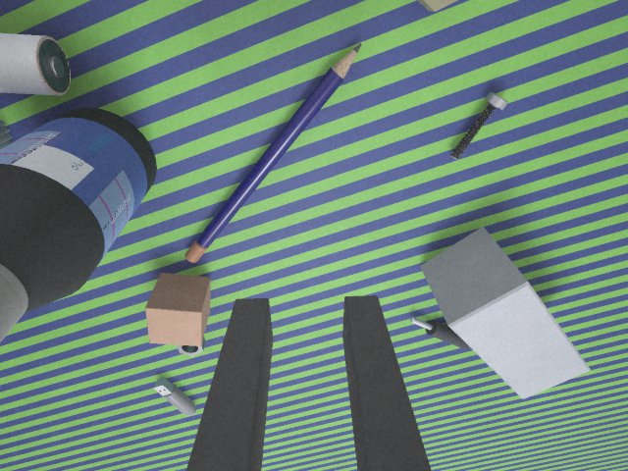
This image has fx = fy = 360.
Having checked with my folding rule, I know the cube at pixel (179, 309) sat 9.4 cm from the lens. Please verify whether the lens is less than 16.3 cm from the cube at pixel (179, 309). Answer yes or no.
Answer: Yes
